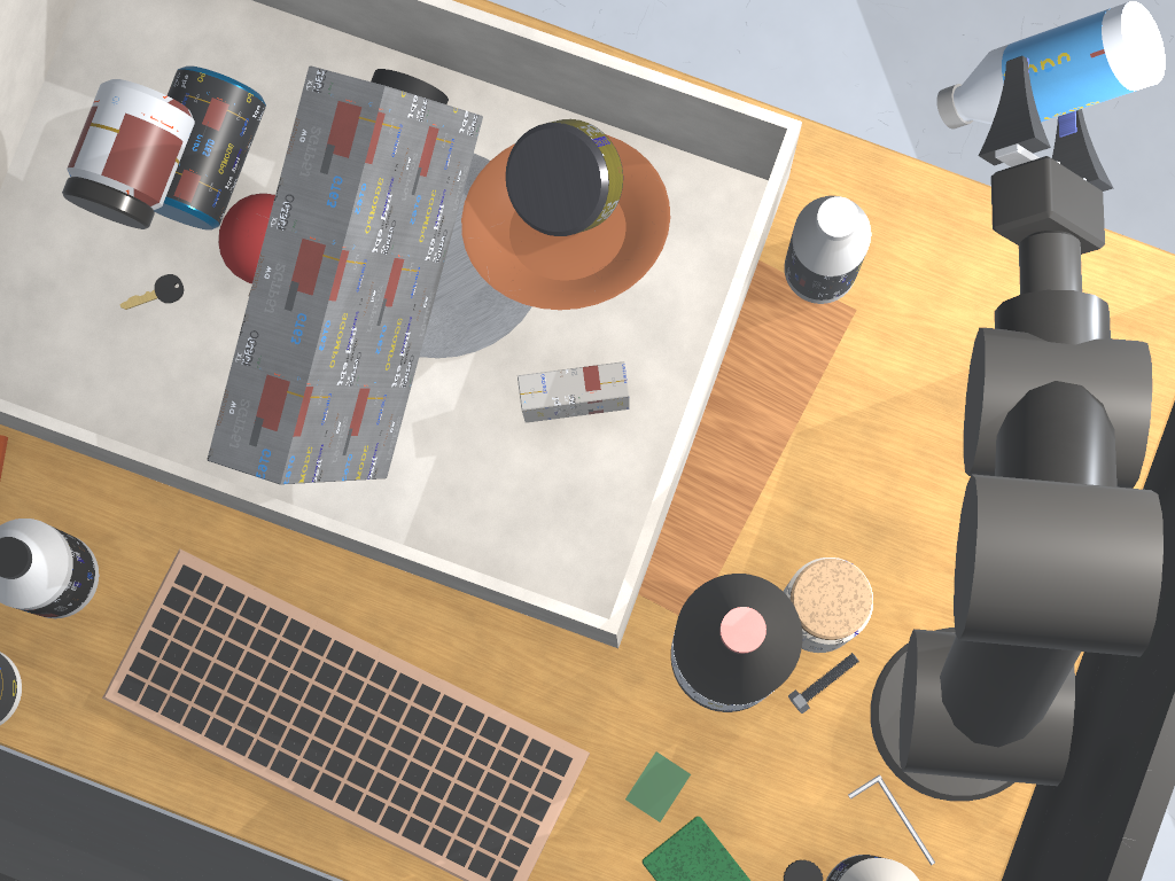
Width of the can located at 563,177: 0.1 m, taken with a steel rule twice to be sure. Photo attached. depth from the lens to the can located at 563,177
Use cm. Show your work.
Real size = 10.0 cm, as given
Edge pixels: (507, 191), (621, 163)
Apparent size = √((621 − 507)² + (191 − 163)²) = 117 px
Focal length ≈ 2560 px
Distance = focal length × real size ÷ apparent size = 2560 × 10.0 ÷ 117 = 218.8 cm
